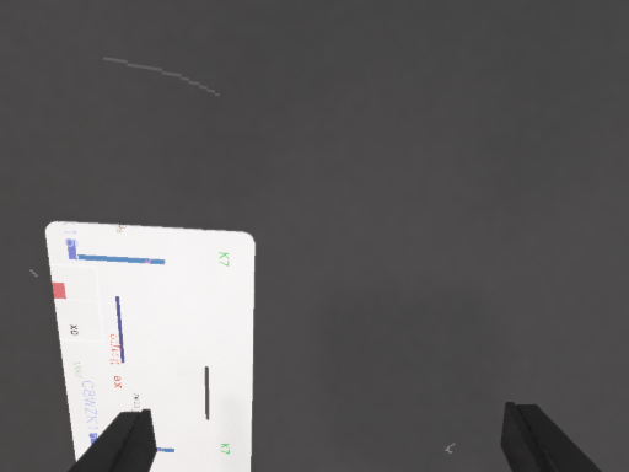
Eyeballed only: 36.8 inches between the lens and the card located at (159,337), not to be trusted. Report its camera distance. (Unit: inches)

5.9 inches

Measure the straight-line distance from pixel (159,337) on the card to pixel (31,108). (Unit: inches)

2.6 inches

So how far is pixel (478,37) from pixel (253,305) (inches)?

3.4 inches

